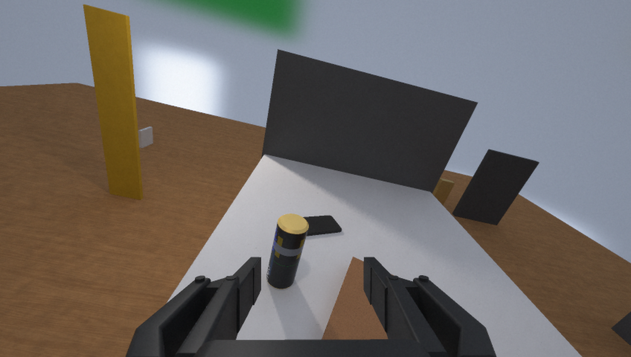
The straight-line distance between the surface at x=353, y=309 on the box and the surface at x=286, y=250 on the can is 14.8 cm.
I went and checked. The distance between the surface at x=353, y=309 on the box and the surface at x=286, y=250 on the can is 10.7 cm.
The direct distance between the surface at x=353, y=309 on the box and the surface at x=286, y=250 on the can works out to 10.7 cm.
